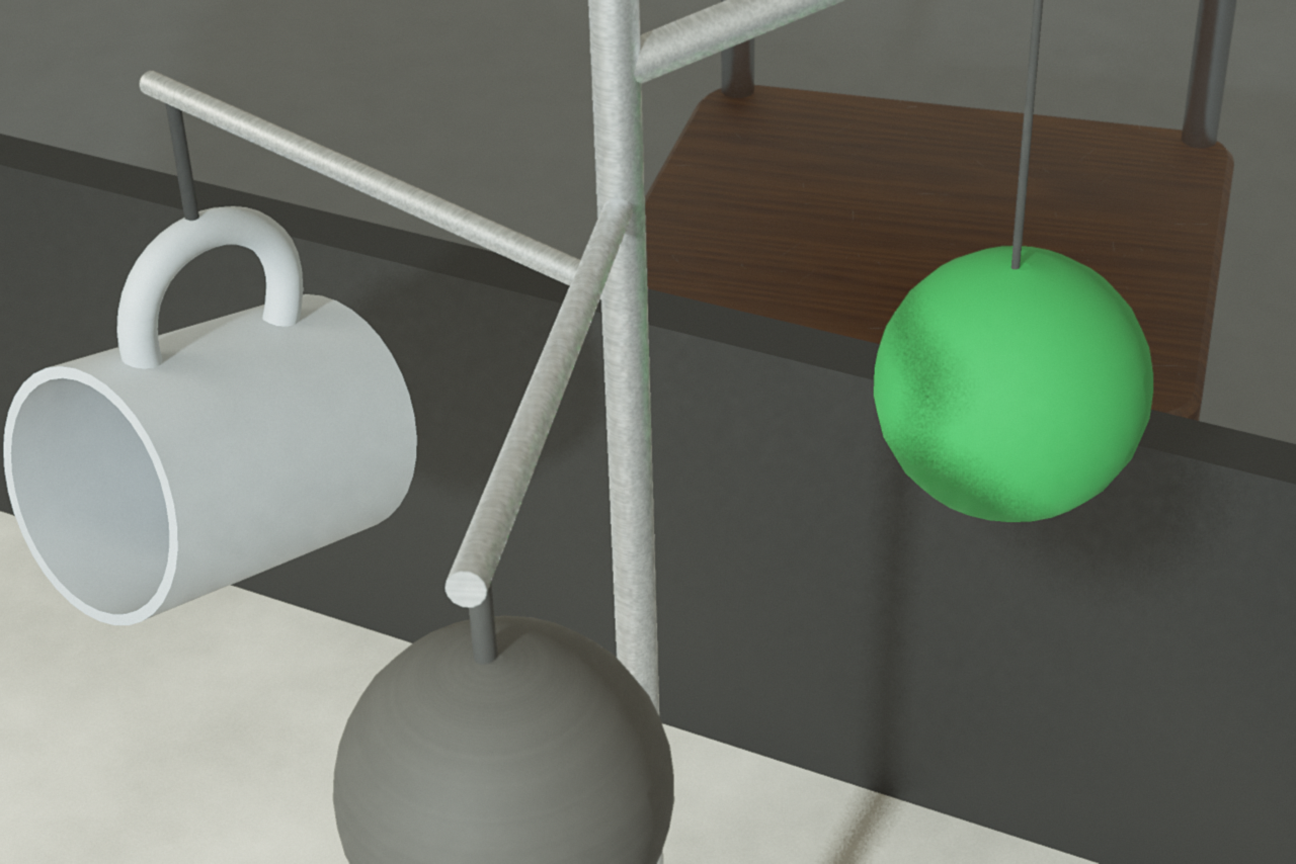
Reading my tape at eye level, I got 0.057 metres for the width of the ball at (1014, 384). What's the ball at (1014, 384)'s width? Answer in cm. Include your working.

Physical size = 5.7 cm (as stated)
Answer: 5.7 cm
